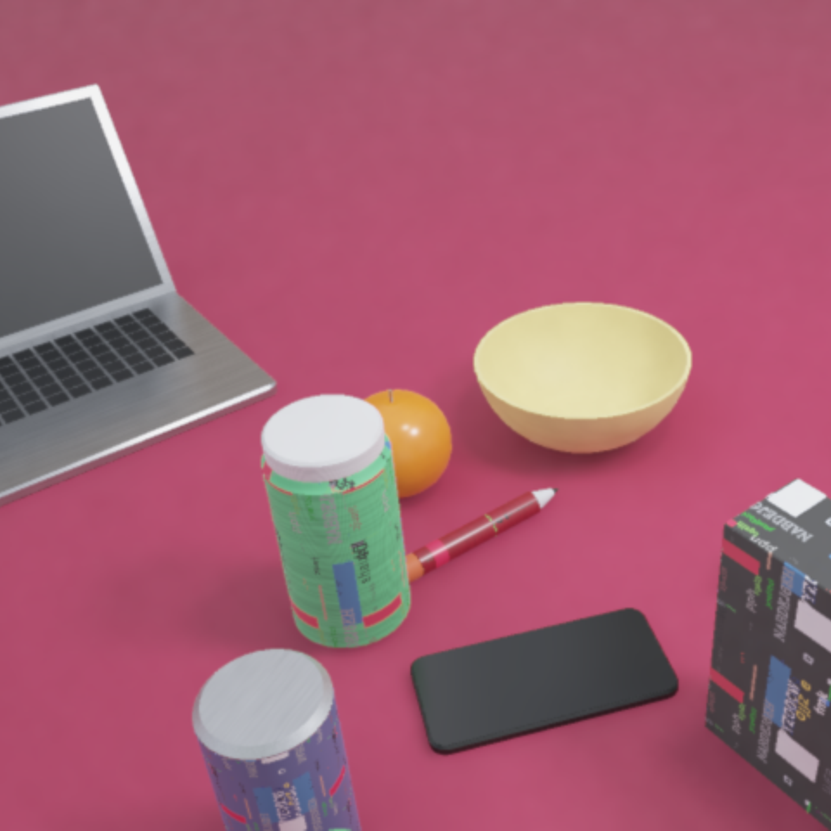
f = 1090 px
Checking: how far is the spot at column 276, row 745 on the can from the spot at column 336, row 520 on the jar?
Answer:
Roughly 167 mm in a straight line.
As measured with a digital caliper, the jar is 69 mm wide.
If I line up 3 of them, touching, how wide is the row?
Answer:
Going by the figure you gave, it's 207 mm.
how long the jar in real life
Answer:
It's 149 mm long.
